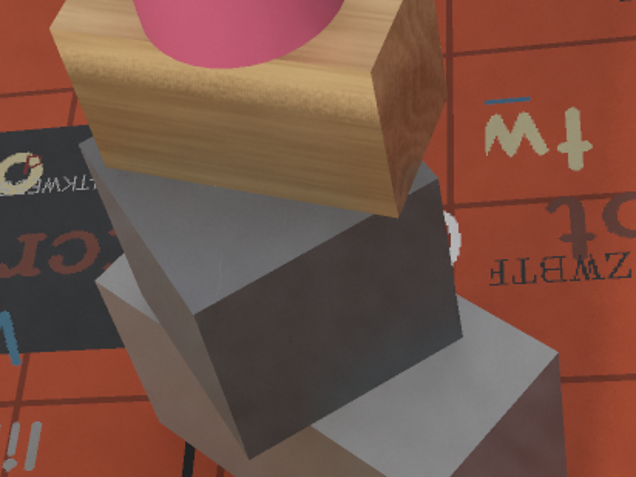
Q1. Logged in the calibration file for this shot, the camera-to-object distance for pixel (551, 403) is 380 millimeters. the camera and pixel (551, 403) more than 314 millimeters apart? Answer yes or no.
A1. yes

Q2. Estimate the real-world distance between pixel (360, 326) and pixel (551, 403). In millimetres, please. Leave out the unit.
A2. 59

